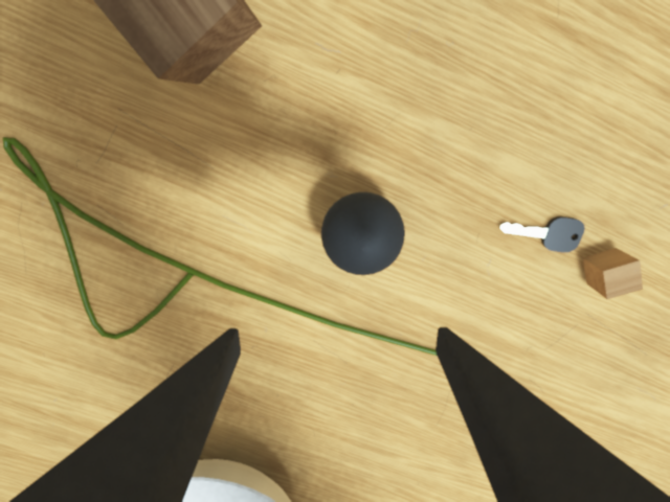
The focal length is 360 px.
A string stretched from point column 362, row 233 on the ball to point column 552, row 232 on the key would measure 11.4 centimeters.
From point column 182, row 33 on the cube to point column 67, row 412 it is 28.1 centimeters.
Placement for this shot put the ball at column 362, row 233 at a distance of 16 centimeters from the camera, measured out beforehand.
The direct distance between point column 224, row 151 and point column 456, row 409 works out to 22.3 centimeters.
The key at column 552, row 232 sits 19.5 centimeters from the camera.
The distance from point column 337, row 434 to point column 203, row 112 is 22.9 centimeters.
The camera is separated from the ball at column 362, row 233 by 16 centimeters.
